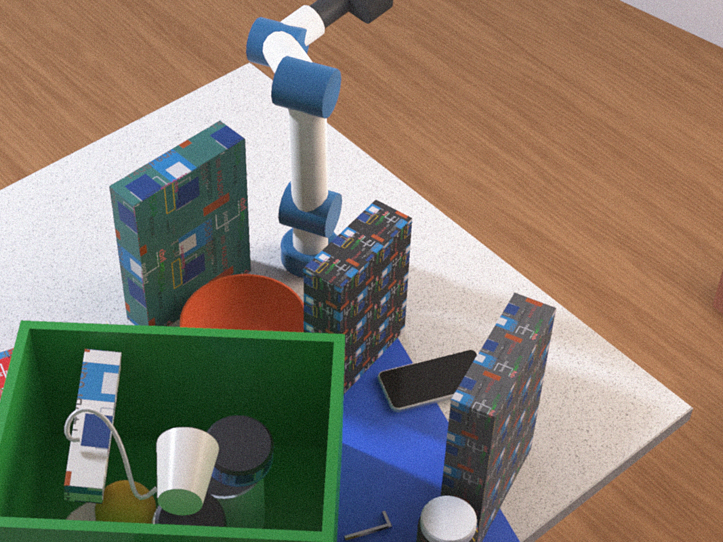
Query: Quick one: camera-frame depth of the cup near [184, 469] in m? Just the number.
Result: 1.69
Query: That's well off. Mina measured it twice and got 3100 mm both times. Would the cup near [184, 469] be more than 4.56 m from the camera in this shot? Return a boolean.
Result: false
